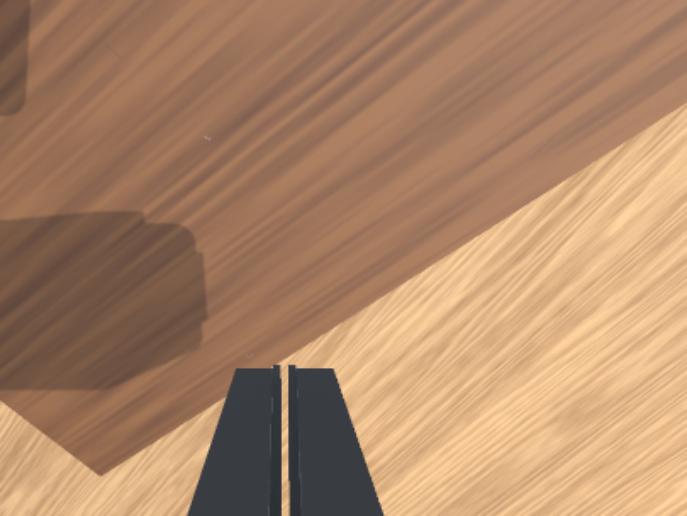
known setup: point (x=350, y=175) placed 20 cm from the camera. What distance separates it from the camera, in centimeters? 20 cm.
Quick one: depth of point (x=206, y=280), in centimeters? 21.3 cm from the camera.
